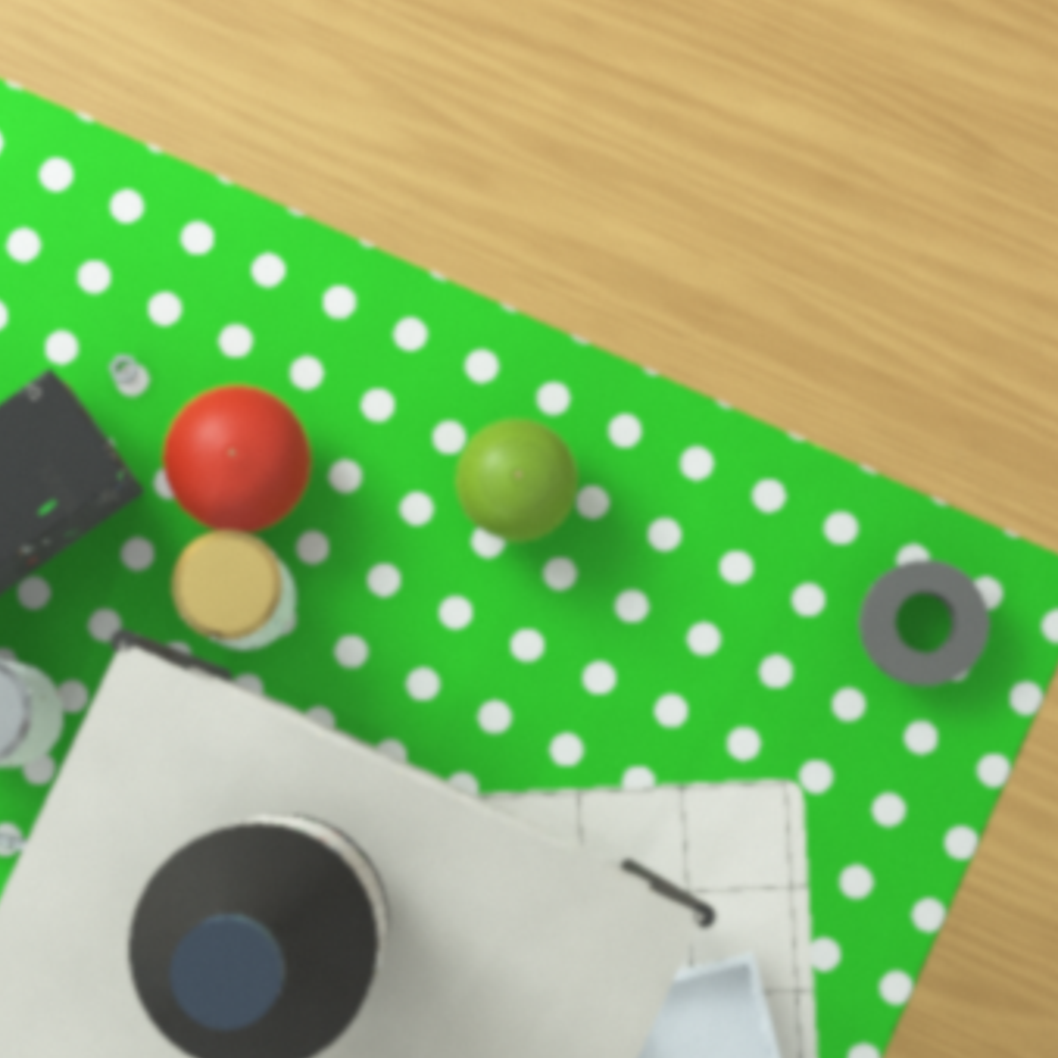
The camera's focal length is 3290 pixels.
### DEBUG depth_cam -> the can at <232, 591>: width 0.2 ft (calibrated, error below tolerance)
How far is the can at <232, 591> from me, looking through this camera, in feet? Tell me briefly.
The camera is 5.4 ft from the can at <232, 591>.

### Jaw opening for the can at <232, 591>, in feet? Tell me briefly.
It's 0.2 ft, as stated.

